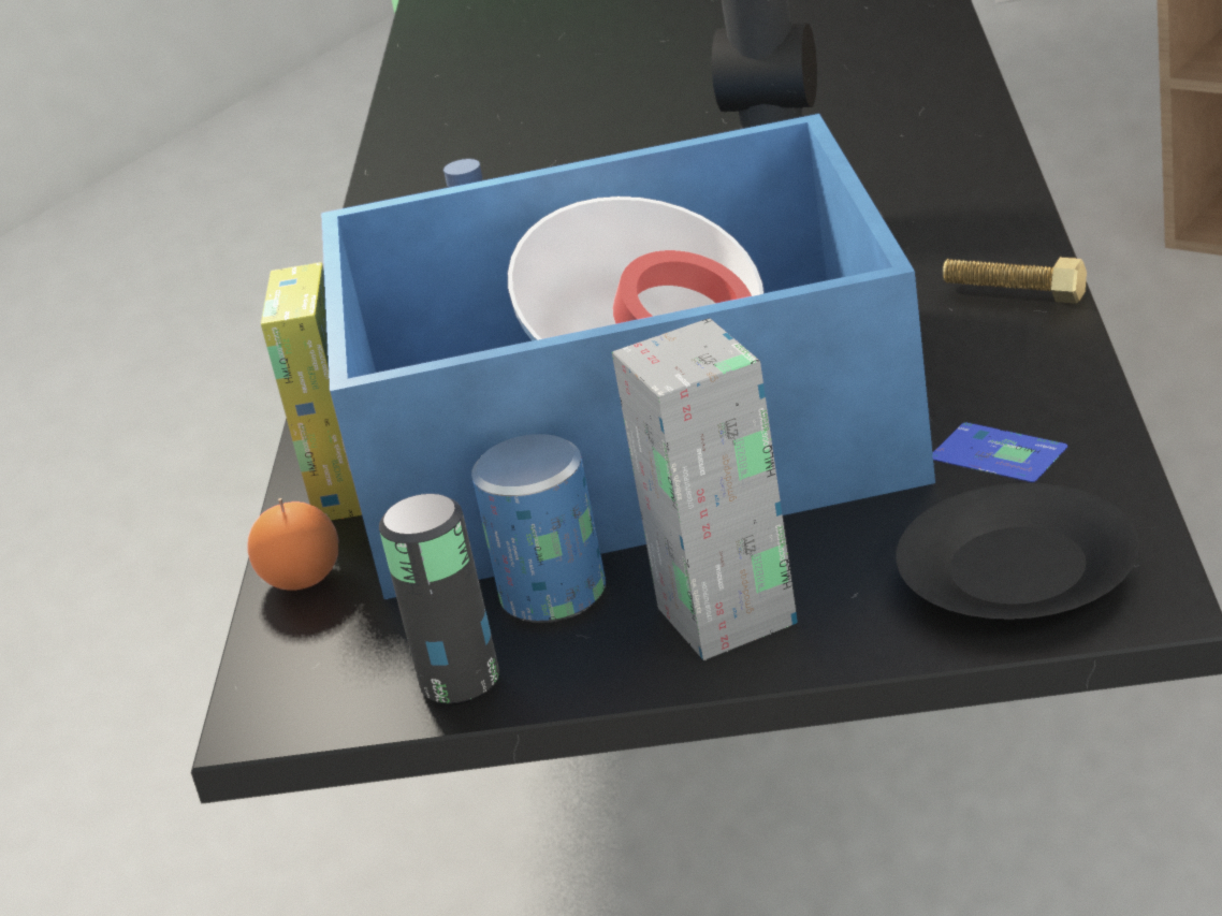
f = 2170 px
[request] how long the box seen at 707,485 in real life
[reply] Approx. 0.21 meters.
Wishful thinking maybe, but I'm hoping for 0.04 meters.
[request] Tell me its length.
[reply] Approx. 0.21 meters.
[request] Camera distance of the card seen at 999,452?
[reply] Approx. 1.58 meters.
